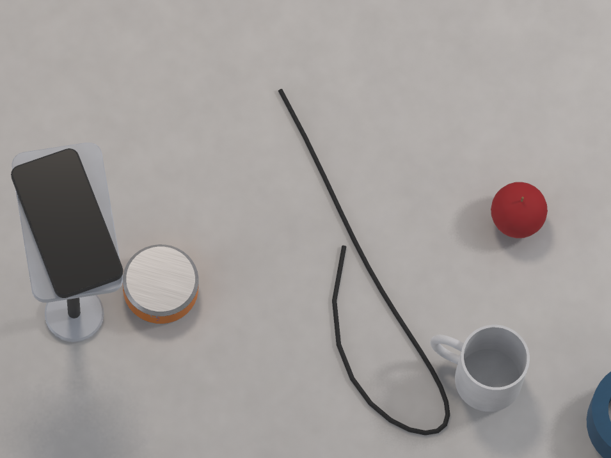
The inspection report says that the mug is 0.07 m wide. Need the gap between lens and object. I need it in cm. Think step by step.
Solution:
True size = 7.0 cm (from the question)
Edge pixels: (454, 380), (523, 340)
Apparent size = √((523 - 454)² + (380 - 340)²) = 80 px
Focal length ≈ 3290 px
Distance = focal length · true size / apparent size = 3290 · 7.0 / 80 = 287.9 cm
